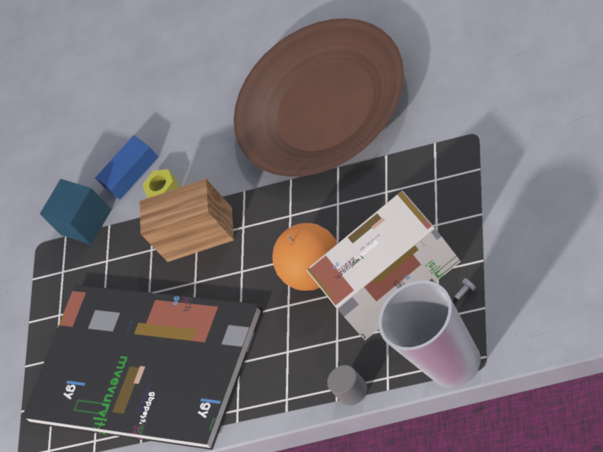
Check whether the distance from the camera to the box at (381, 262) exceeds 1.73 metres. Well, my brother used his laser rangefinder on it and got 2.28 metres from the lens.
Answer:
Yep
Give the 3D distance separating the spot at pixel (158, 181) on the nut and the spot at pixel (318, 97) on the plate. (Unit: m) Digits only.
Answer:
0.19
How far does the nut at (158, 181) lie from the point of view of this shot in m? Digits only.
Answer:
2.54
